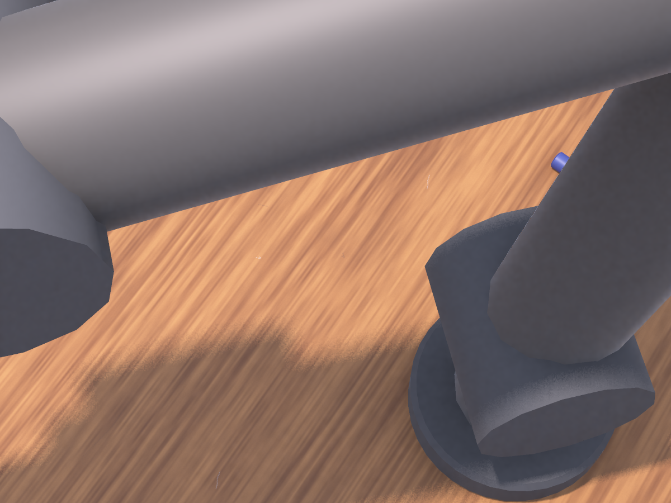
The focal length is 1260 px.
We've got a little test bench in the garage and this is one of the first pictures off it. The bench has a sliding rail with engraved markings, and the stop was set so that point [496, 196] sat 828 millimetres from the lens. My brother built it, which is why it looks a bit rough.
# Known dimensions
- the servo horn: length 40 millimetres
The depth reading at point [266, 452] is 754 millimetres.
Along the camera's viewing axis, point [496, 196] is 828 millimetres out.
